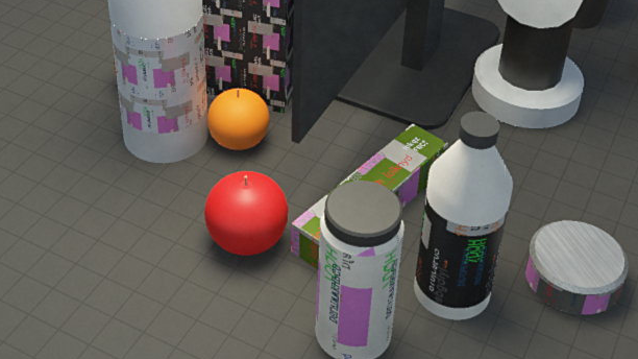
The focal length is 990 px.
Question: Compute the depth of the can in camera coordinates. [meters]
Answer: 0.855

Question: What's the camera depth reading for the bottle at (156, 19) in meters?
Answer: 0.896

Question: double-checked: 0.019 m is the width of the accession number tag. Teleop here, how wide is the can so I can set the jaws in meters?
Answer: 0.082

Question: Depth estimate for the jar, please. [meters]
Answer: 0.741

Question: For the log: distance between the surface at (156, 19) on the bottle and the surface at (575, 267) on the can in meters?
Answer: 0.429

